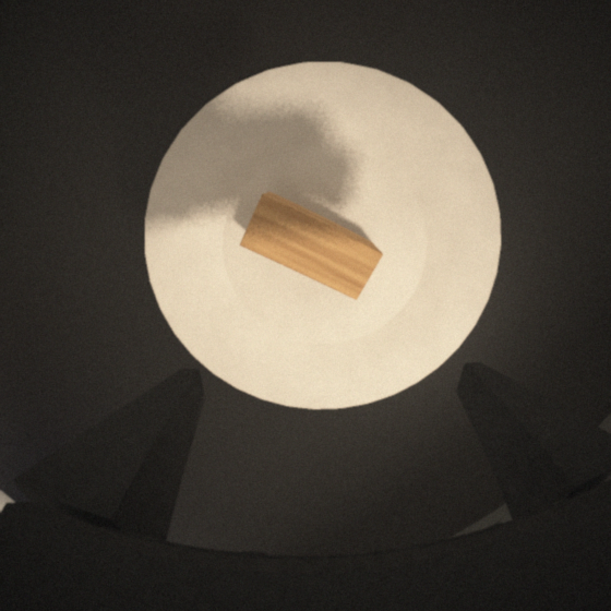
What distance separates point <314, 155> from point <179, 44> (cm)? 14.3
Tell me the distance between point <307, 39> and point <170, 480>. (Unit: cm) 25.8
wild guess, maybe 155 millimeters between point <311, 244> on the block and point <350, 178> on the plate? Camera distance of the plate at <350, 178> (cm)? 20.5
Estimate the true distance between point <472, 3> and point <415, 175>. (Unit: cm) 17.4
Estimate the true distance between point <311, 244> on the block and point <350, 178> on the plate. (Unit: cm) 6.3
